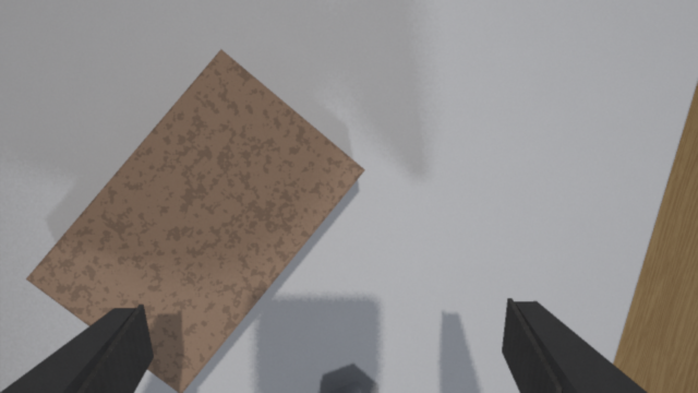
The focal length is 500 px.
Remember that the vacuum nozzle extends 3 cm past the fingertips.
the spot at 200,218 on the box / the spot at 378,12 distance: 9 cm.
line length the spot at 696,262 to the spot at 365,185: 128 cm.
